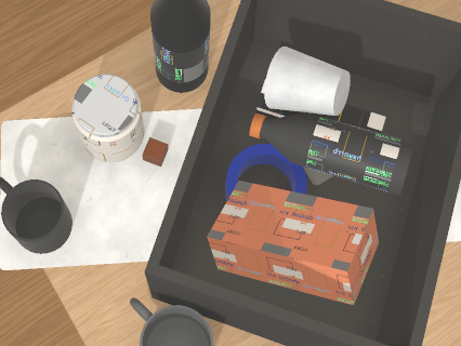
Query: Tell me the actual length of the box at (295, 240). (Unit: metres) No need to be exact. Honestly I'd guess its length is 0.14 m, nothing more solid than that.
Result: 0.19 m
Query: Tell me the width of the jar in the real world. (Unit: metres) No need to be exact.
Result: 0.08 m
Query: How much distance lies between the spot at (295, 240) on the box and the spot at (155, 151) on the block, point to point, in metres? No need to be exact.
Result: 0.26 m
